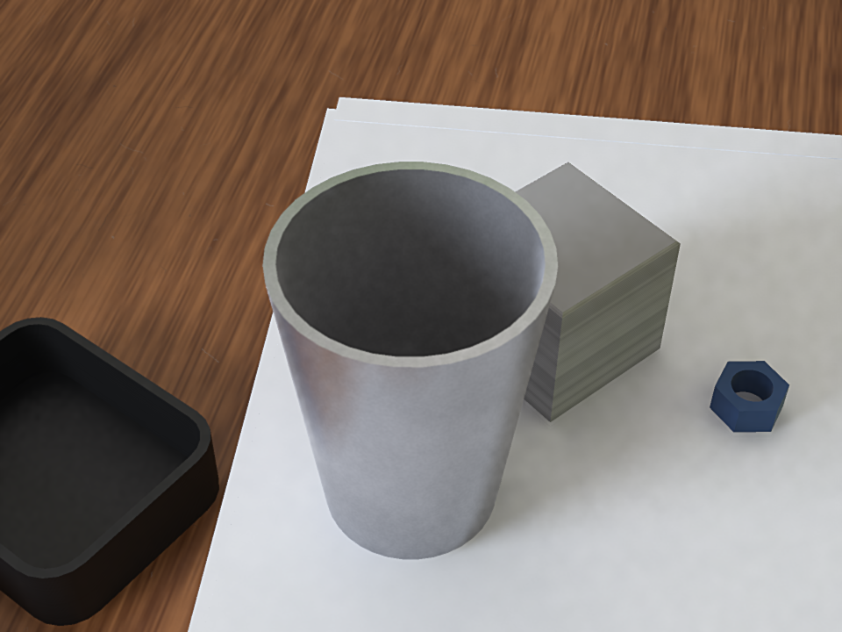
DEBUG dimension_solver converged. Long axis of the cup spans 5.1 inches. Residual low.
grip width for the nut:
1 inch.
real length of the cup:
5.1 inches.
